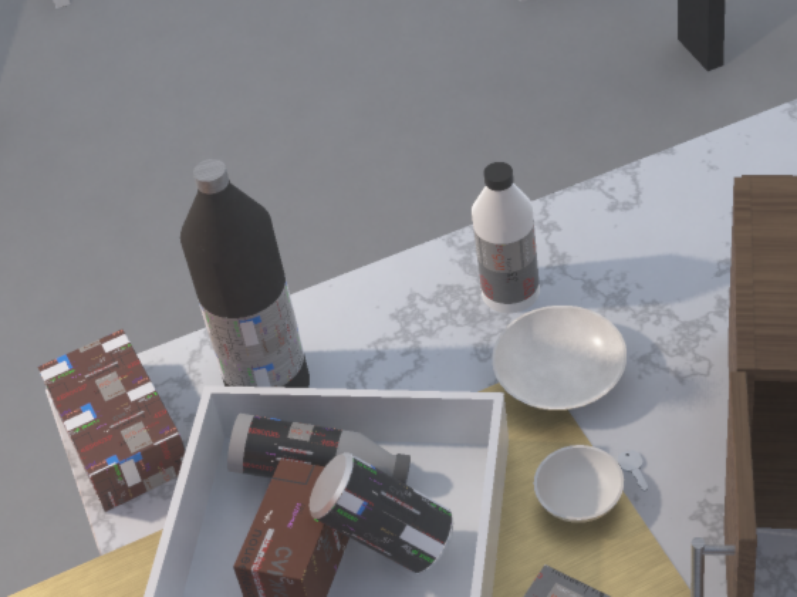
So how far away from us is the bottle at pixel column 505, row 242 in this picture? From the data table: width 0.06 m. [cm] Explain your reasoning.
Actual span ≈ 6.0 cm, as given
Endpoints: (475, 241), (534, 233)
Span in the image = sqrt((534 - 475)^2 + (241 - 233)^2) = 60 px
Focal length ≈ 1580 px
Distance = focal length * actual span / span in the image = 1580 * 6.0 / 60 = 158.0 cm
